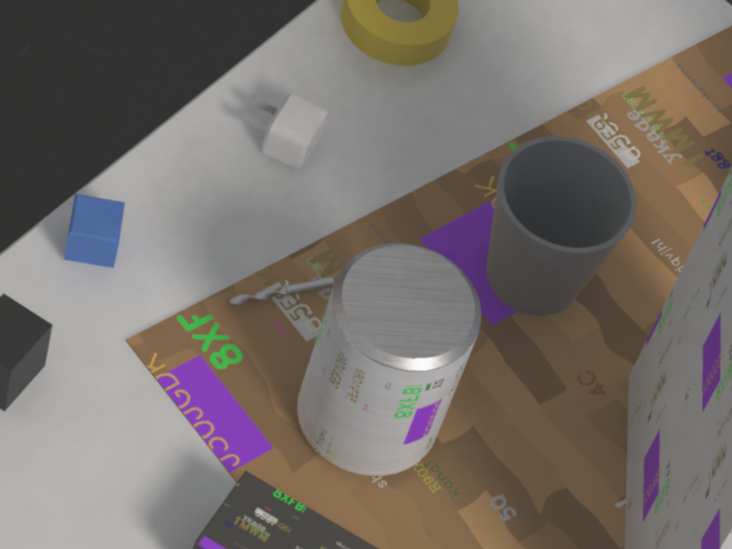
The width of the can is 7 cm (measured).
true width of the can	7 cm
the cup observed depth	151 cm
